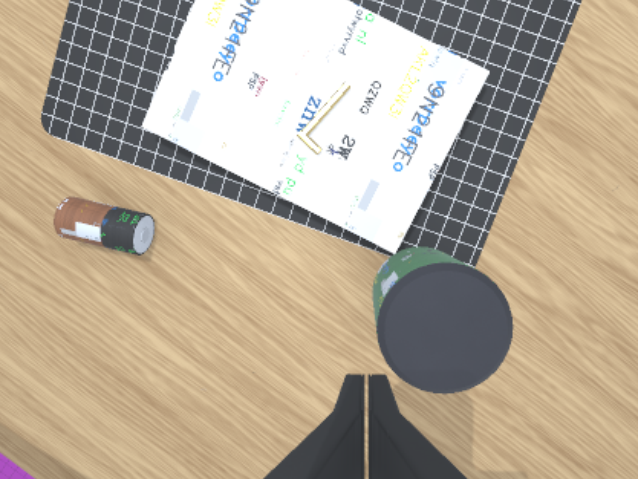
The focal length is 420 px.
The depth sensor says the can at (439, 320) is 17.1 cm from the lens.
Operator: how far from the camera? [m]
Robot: 0.171
